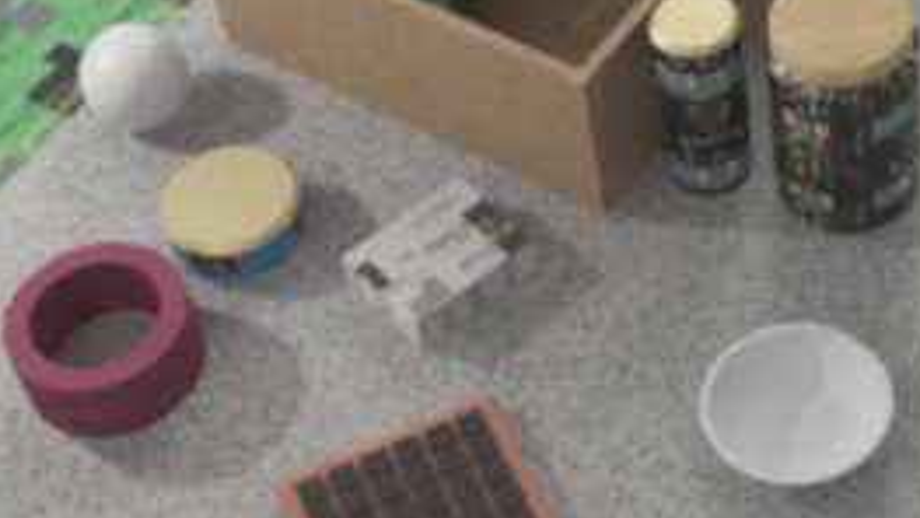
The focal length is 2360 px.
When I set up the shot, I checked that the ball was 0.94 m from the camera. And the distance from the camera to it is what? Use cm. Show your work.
Depth = 94.0 cm (as stated)
There's nothing to calculate: the depth is 94.0 cm.
